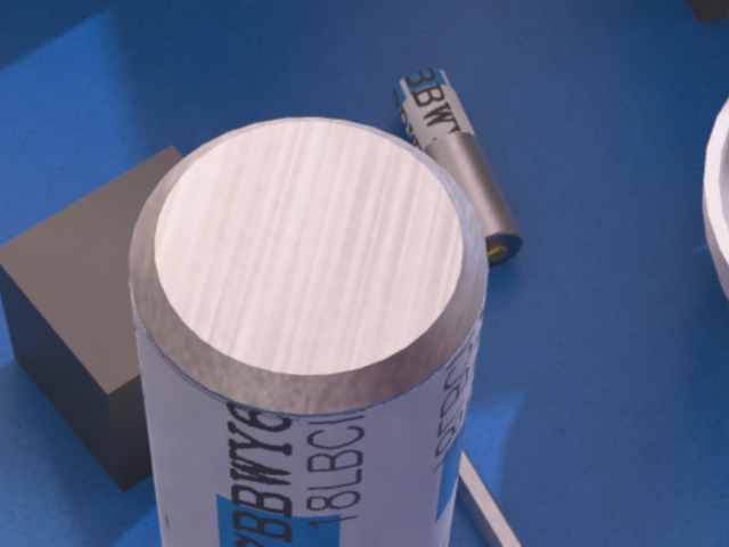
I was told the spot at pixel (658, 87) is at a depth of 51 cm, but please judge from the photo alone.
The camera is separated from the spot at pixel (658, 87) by 47.4 cm.
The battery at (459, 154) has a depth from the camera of 44.2 cm.
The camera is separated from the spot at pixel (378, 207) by 28.5 cm.
